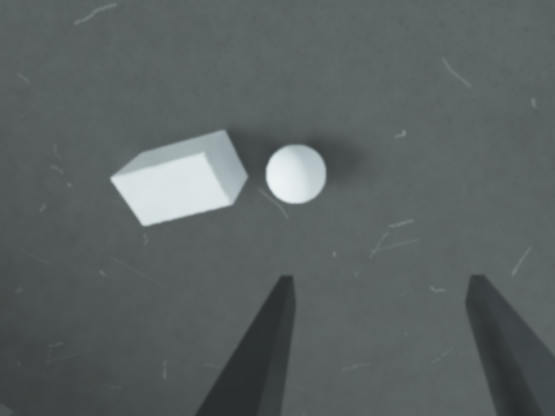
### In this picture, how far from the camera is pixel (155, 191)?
about 9 in

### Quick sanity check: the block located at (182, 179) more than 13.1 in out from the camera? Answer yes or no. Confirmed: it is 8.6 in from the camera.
no

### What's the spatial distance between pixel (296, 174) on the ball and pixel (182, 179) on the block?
about 2.6 in

